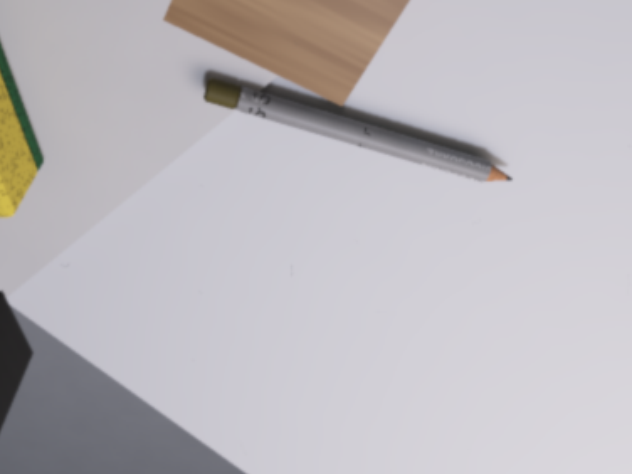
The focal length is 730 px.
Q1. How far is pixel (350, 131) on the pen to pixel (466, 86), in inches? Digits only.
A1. 1.7

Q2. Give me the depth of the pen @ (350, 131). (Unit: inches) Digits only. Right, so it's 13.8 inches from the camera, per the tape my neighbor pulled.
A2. 13.8

